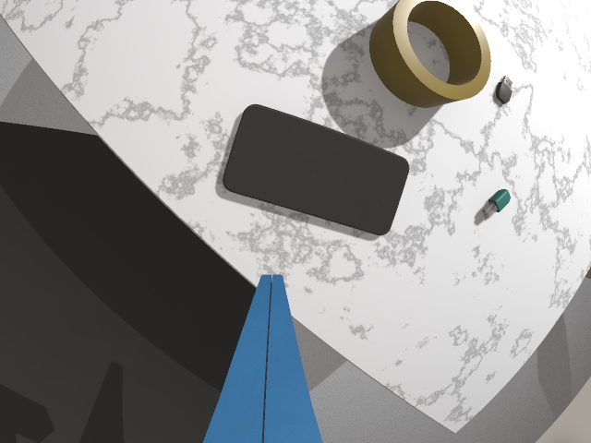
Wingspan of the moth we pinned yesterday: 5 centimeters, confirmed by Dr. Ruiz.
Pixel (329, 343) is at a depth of 28 centimeters.
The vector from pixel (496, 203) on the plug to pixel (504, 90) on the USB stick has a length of 12 centimeters.
